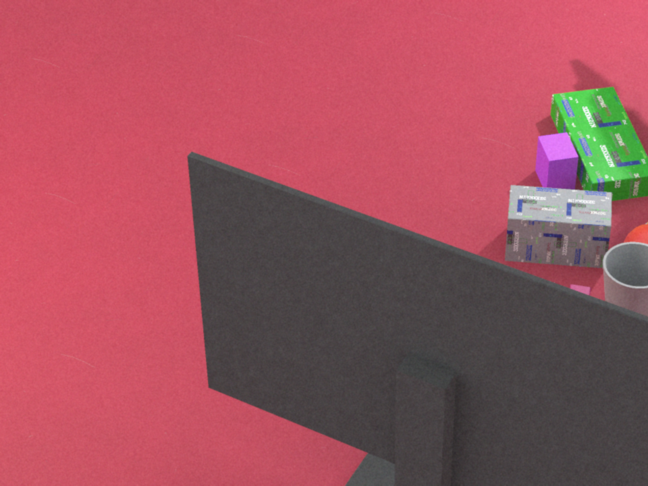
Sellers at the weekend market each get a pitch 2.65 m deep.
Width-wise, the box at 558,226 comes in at 0.13 m.
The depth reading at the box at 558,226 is 2.25 m.
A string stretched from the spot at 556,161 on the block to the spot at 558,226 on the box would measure 0.14 m.
